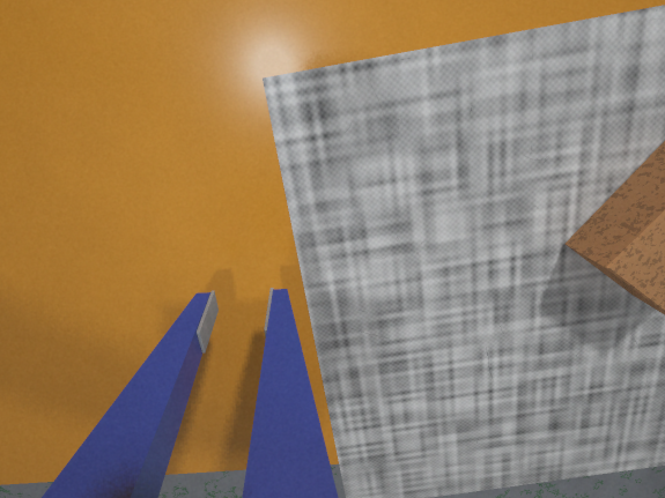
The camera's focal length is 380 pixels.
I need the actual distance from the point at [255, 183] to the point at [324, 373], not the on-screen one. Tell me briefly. ~11.6 centimetres
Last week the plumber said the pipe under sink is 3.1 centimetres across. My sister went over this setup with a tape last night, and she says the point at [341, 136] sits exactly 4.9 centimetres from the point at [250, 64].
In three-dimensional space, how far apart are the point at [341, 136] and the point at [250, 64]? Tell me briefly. 4.9 centimetres, going by the figure you gave.
